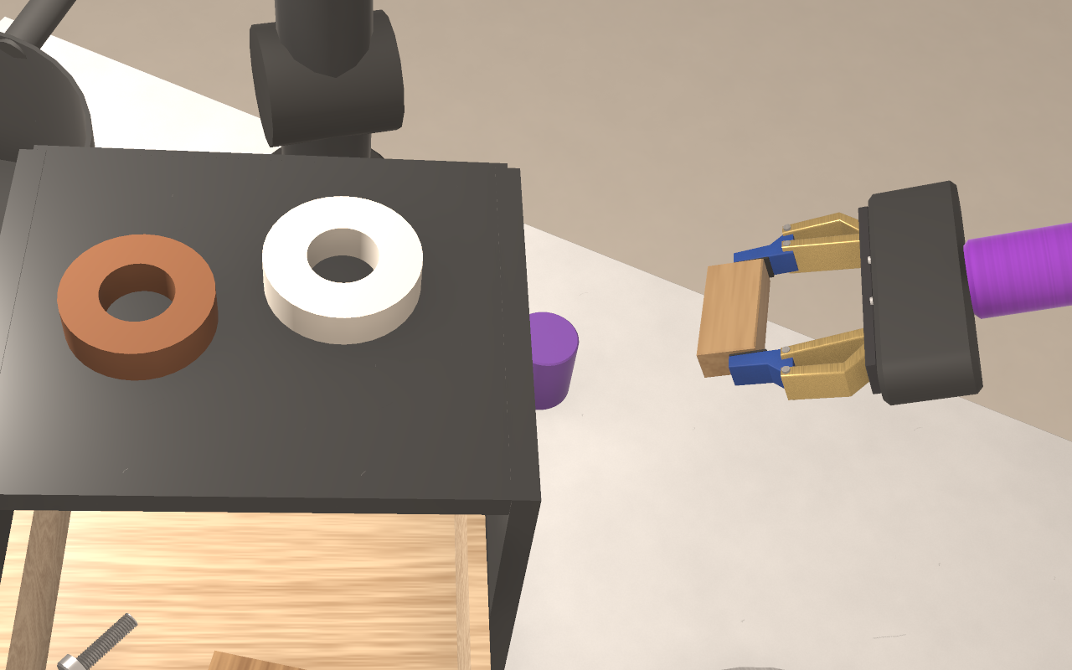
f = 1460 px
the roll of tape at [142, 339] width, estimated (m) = 0.064
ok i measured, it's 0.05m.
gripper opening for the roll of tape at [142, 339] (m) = 0.05
